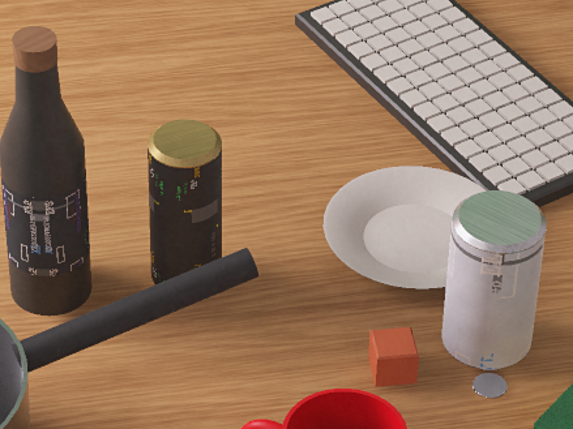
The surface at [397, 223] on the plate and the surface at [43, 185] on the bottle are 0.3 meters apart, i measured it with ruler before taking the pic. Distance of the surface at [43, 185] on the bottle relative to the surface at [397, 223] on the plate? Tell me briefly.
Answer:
From what you told me, 0.3 meters.
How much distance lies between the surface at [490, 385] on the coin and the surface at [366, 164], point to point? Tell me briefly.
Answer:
0.26 meters
